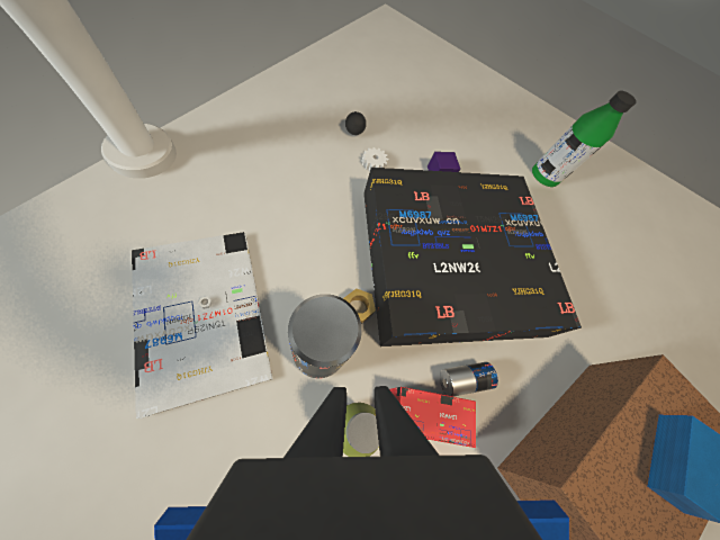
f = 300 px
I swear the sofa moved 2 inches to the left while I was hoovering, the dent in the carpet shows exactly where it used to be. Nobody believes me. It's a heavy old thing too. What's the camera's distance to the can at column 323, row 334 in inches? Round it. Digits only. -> 10
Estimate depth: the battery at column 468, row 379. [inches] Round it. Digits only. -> 14
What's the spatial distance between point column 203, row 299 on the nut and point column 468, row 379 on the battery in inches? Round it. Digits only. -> 13
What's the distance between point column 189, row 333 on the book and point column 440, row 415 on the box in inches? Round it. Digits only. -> 12
